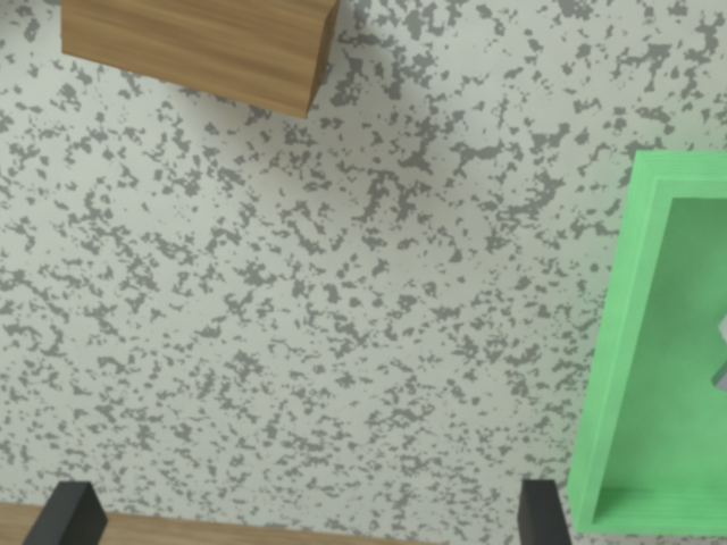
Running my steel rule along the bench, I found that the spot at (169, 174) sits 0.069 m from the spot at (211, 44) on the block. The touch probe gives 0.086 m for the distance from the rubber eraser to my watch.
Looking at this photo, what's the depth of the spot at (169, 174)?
The camera is 0.213 m from the spot at (169, 174).

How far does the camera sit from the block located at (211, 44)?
0.154 m from the camera.

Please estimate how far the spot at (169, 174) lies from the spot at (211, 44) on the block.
0.069 m, going by the figure you gave.

